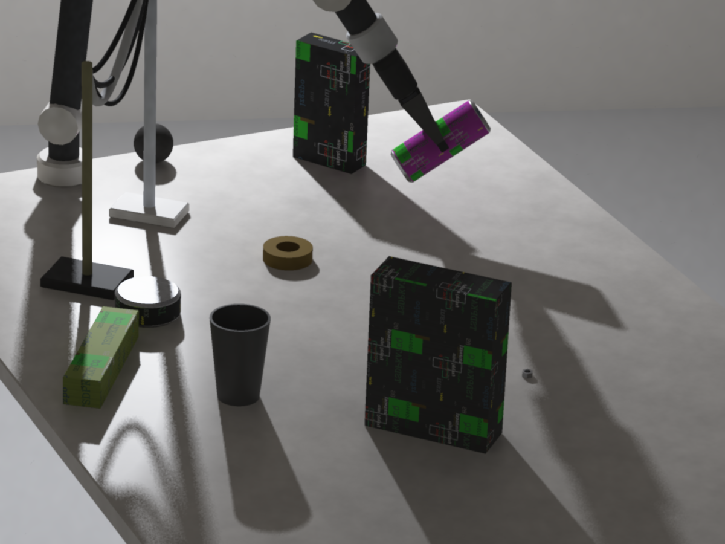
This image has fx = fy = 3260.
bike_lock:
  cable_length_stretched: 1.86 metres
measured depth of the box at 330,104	4.6 metres
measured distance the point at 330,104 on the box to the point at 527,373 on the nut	0.67 metres
